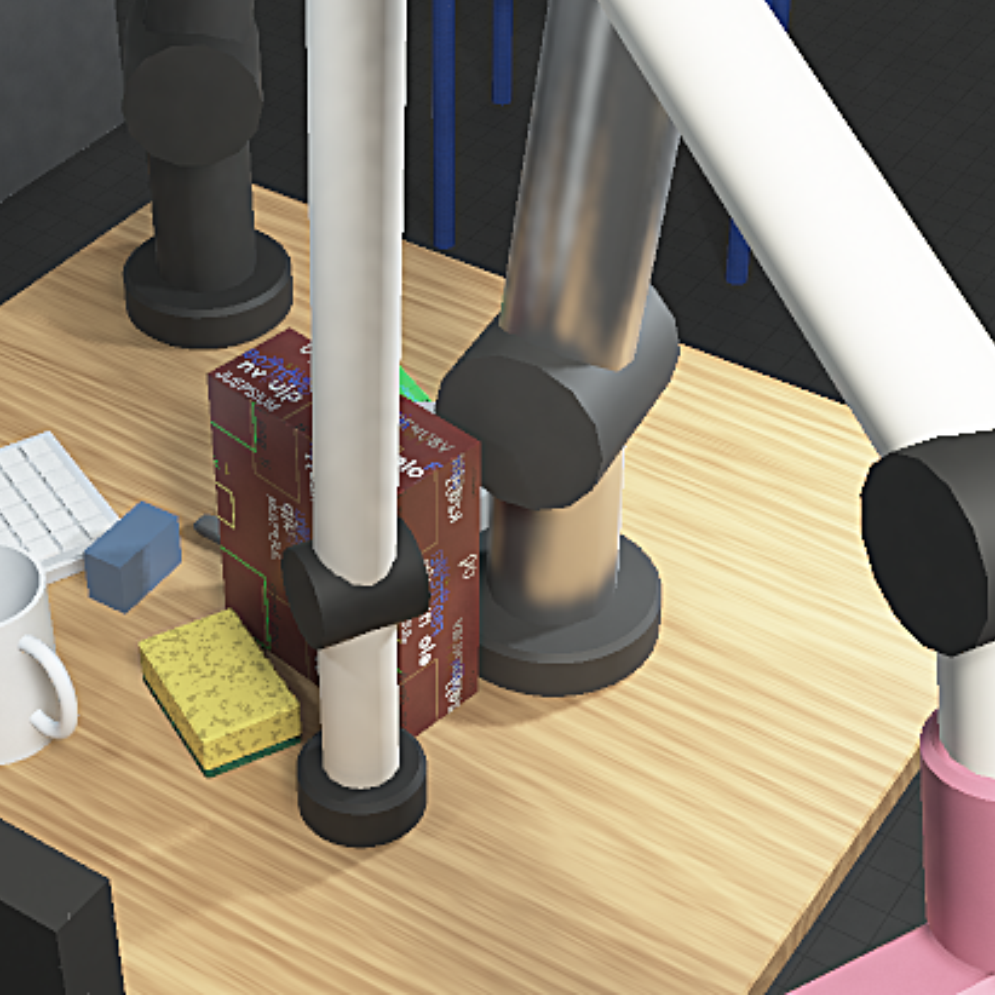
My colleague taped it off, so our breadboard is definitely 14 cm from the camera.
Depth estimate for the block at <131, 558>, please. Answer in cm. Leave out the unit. 139
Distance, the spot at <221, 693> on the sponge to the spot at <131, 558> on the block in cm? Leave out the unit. 13
